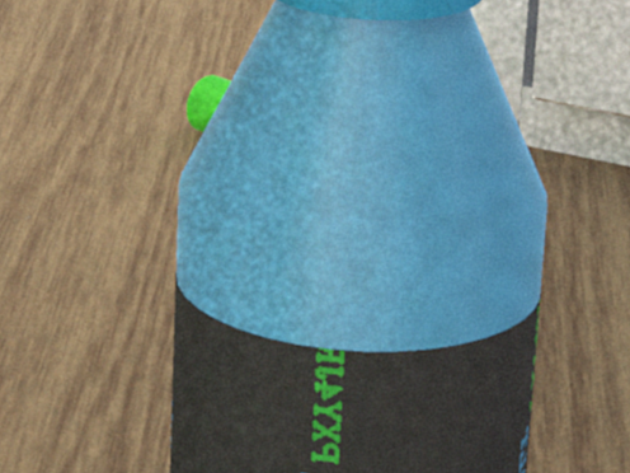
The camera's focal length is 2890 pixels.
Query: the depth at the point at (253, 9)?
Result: ~82.2 cm
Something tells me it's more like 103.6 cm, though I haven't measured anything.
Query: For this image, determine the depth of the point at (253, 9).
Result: ~82.2 cm
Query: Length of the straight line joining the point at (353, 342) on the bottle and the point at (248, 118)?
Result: ~3.4 cm
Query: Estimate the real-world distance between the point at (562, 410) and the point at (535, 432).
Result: ~1.3 cm
